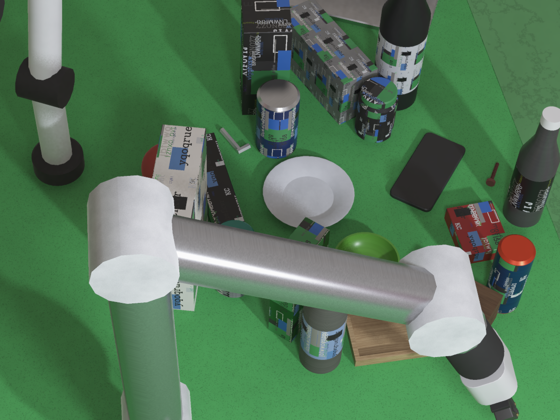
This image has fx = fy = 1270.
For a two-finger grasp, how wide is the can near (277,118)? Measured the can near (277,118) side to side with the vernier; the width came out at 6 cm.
6 cm
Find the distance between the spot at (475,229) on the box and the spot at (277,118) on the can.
32 cm
